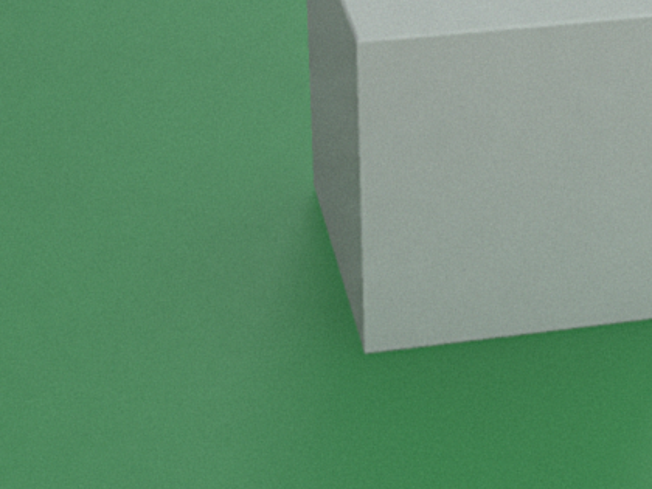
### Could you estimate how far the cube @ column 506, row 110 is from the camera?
About 262 millimetres from the camera.

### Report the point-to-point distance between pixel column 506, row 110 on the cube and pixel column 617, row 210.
approx 23 millimetres

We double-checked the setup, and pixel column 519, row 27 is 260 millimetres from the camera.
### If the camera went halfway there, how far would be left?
That comes to 130 millimetres.

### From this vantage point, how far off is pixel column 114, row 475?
It's 262 millimetres away.

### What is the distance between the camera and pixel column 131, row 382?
279 millimetres.

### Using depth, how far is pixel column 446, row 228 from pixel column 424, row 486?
37 millimetres

